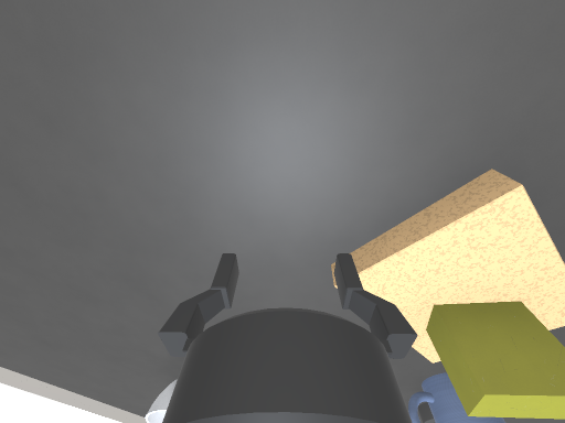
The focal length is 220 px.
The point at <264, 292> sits 218 millimetres from the camera.
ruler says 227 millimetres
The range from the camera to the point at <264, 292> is 227 millimetres.
